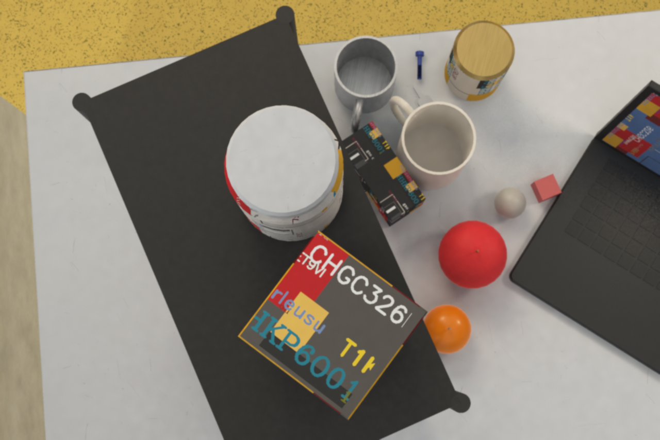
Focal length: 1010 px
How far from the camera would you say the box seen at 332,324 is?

0.536 m.

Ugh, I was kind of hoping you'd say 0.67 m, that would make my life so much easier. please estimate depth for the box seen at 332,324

It's roughly 0.536 m from the lens.

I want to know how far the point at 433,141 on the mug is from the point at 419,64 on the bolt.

I get 0.103 m.

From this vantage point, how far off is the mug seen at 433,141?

1.306 m.

